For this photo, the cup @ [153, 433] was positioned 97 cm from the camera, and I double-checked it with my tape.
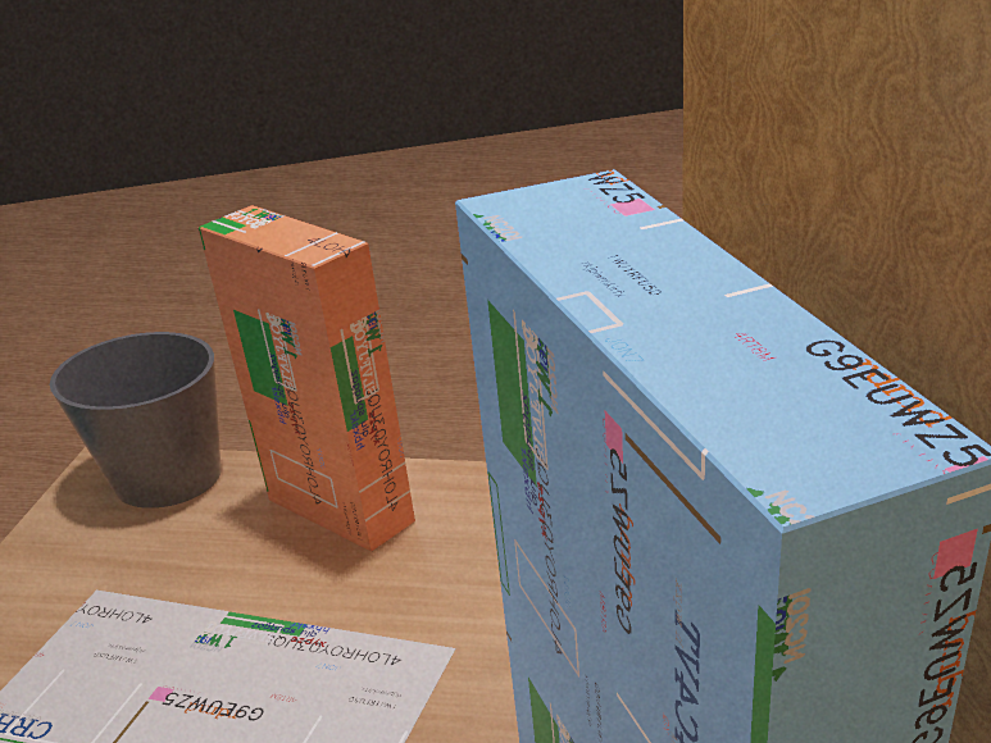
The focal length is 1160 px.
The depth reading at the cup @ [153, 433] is 97 cm.
